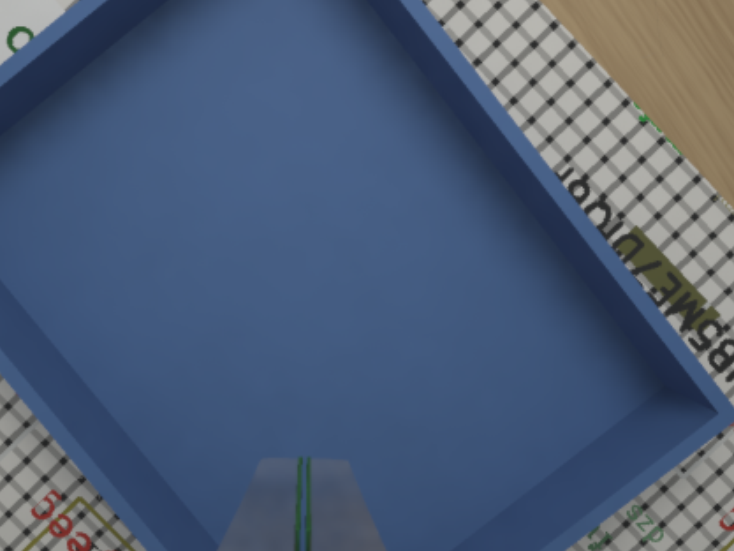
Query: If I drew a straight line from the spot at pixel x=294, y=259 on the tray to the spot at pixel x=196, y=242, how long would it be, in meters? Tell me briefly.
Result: 0.044 meters or so.
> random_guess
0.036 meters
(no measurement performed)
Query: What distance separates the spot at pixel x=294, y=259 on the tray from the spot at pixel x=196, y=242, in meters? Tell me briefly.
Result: About 0.044 meters, straight-line.
